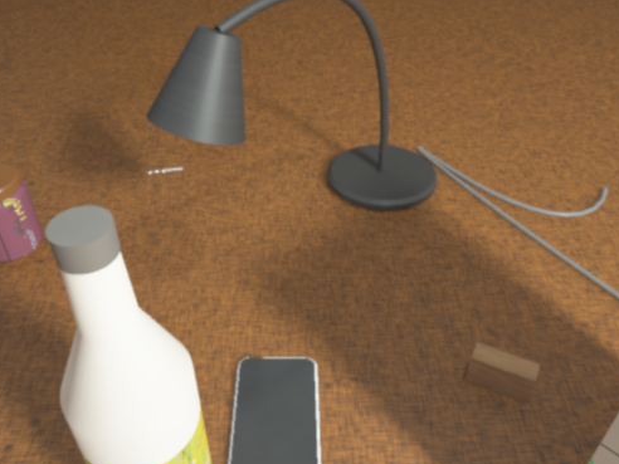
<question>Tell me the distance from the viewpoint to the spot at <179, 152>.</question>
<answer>872 mm.</answer>
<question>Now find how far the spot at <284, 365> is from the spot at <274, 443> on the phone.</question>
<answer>82 mm.</answer>
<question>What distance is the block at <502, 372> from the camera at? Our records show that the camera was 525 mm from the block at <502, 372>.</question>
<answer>525 mm.</answer>
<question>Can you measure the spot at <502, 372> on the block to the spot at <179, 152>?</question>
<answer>572 mm.</answer>
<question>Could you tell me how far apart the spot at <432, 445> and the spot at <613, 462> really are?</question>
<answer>188 mm.</answer>
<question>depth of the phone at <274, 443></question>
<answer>488 mm.</answer>
